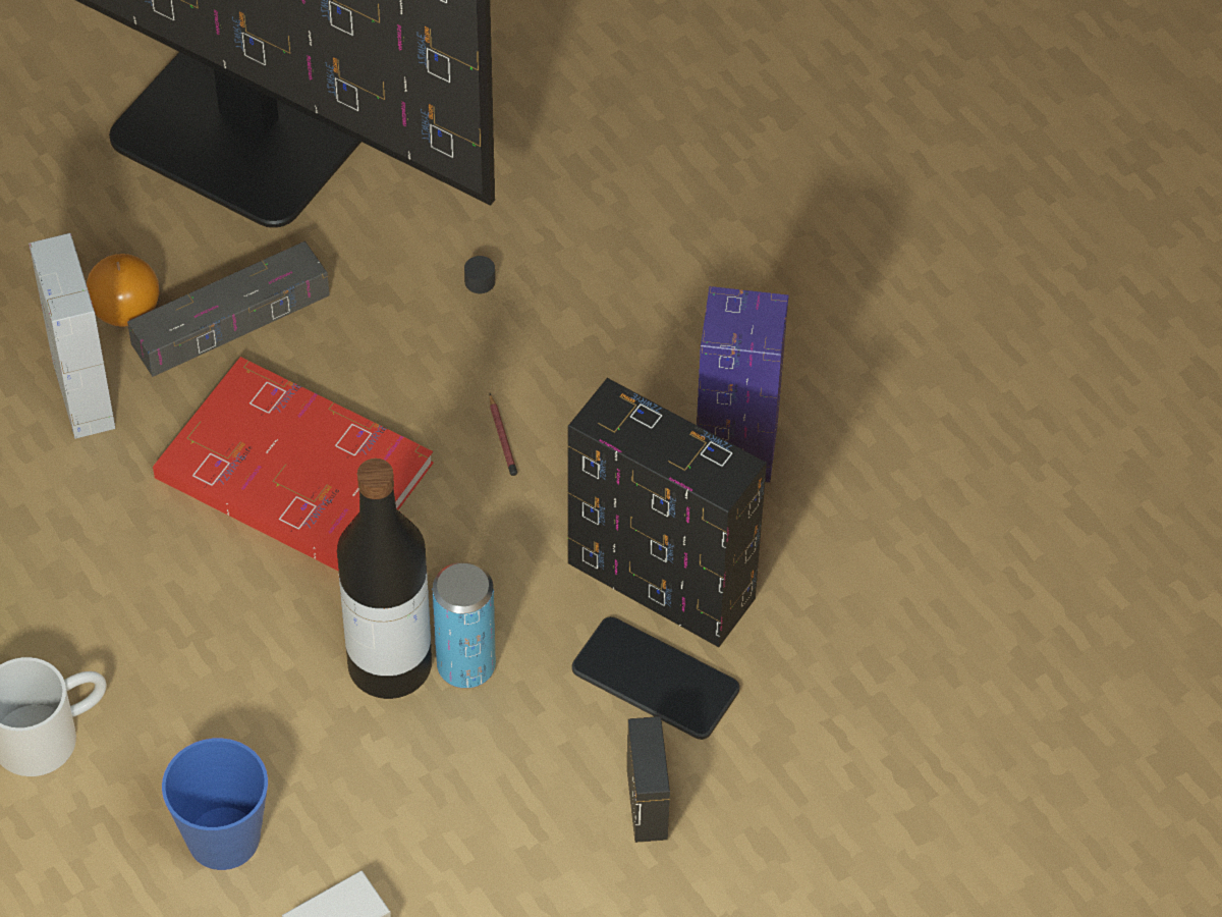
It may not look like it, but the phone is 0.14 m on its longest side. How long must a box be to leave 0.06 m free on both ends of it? 0.26 m
